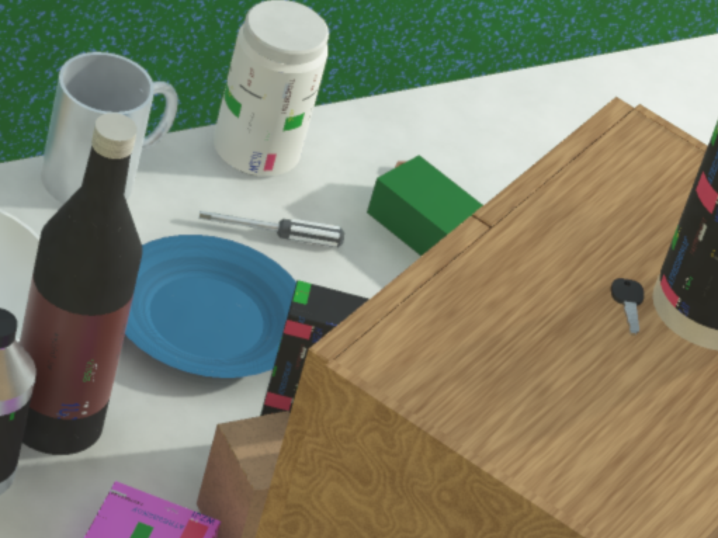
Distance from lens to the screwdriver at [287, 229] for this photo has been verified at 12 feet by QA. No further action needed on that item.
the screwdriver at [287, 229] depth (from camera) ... 12 feet.
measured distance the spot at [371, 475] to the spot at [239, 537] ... 2.9 feet.
